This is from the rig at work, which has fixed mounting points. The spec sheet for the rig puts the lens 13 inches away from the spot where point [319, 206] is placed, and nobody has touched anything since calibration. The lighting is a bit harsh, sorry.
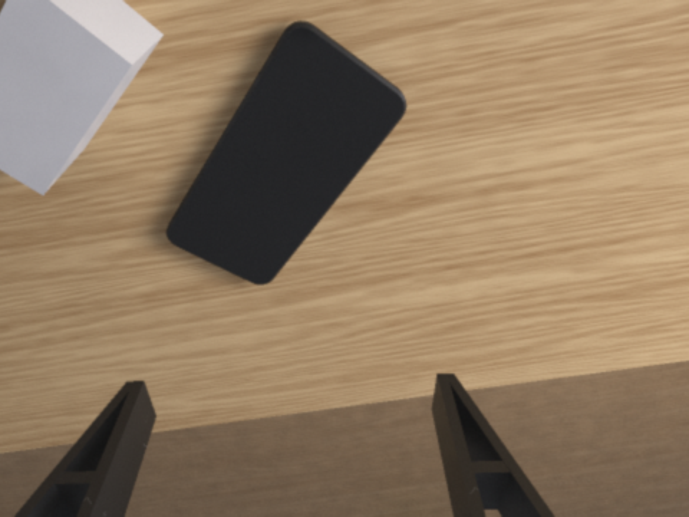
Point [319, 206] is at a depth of 13 inches.
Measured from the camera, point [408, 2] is 10.6 inches away.
